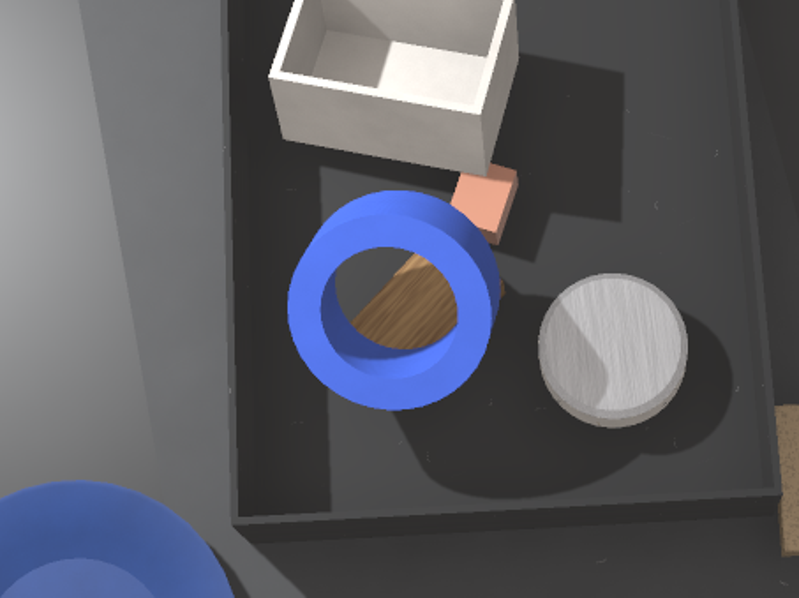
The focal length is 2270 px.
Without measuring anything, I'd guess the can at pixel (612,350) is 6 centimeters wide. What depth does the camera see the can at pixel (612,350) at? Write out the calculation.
Real size ≈ 8.4 cm
Endpoints: (538, 350), (686, 350)
Size in the image = 686 - 538 = 148 px
Distance = focal length × real size / size in the image = 2270 × 8.4 / 148 = 128.8 cm
